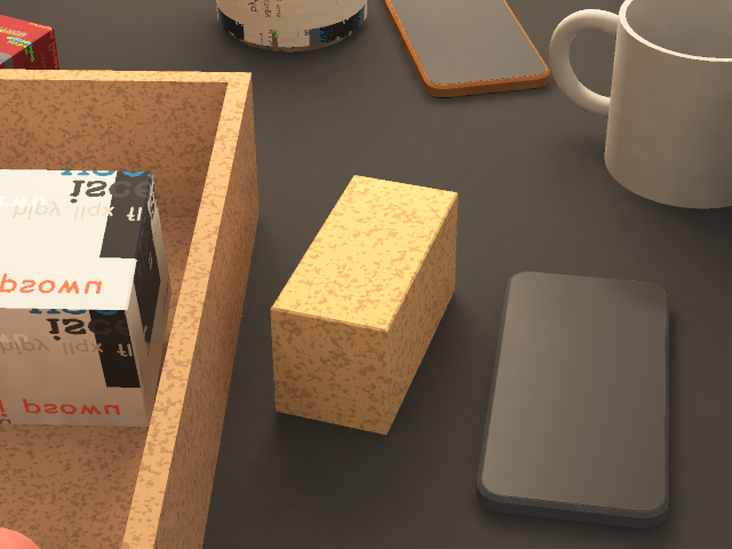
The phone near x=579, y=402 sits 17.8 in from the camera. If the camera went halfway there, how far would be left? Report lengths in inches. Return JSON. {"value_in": 8.9}
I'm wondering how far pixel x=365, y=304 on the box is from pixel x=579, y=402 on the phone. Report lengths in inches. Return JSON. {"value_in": 2.8}
